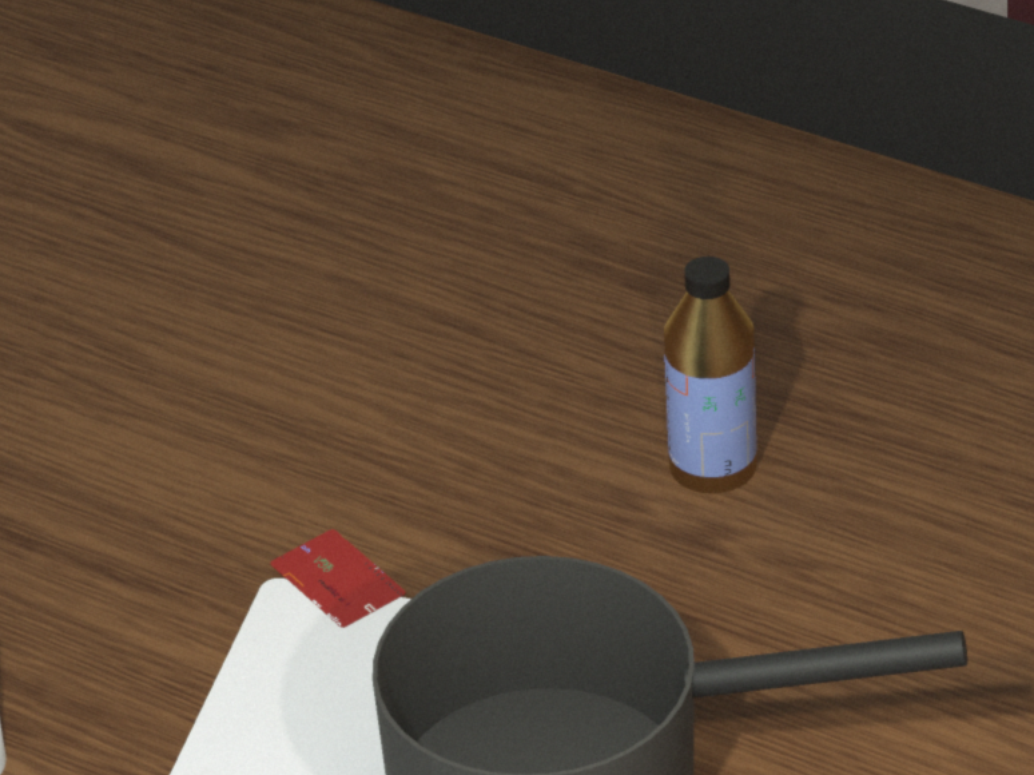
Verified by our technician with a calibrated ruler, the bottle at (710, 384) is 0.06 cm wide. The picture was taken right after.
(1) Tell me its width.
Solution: About 0.06 m, going by the photo. Is 0.06 cm a typo?
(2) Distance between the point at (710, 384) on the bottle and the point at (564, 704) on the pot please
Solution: 0.25 m.
